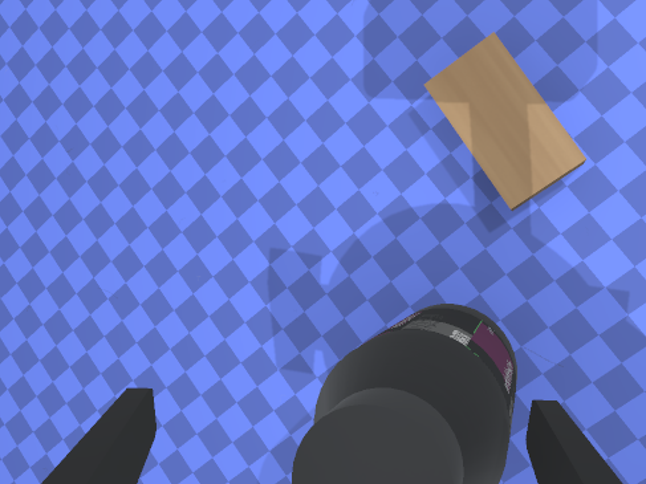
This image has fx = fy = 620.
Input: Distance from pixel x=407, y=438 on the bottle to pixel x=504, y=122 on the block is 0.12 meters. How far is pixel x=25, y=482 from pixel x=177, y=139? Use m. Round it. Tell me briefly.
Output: 0.16 meters
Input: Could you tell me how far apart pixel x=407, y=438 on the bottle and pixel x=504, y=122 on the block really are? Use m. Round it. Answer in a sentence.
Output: I'll go with the given 0.12 meters.
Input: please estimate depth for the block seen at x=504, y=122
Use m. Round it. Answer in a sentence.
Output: The camera is 0.19 meters from the block seen at x=504, y=122.
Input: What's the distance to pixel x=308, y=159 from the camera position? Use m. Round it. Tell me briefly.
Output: 0.23 meters.
